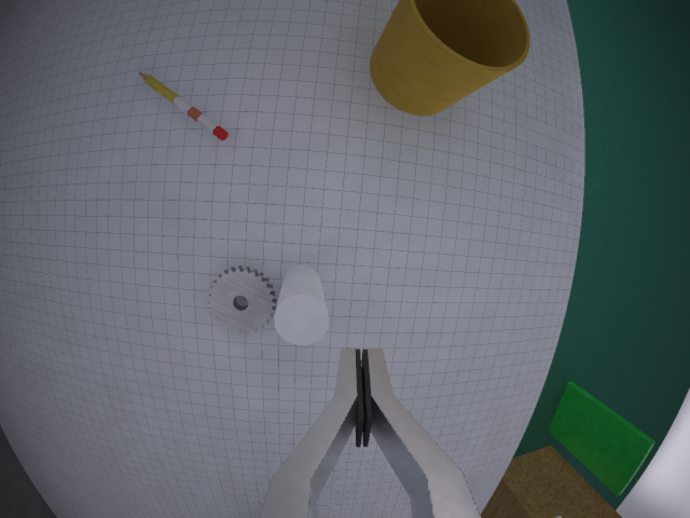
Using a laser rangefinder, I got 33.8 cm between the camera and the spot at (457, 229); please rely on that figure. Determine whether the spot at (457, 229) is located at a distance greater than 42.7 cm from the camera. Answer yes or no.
No
